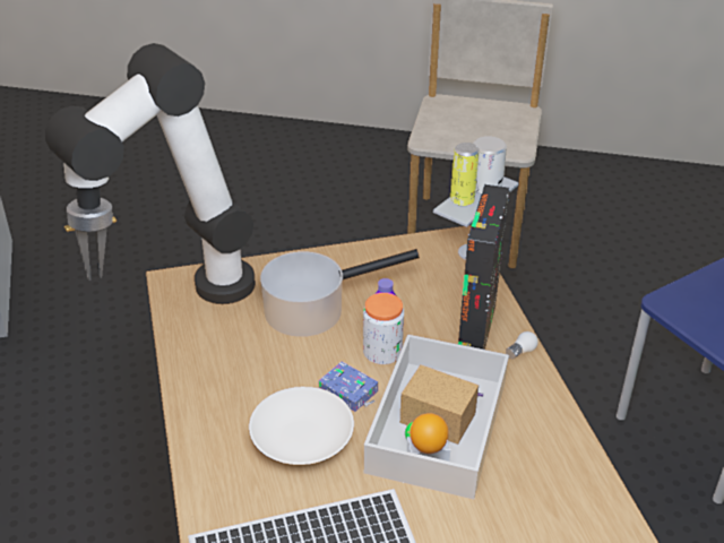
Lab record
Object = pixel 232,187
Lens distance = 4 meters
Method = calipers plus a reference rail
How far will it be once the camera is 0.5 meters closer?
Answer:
3.5 meters.
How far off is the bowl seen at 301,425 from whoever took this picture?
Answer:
Around 1.8 meters.
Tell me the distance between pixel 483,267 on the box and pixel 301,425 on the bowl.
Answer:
Around 0.4 meters.
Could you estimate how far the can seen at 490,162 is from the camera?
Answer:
Around 2.1 meters.
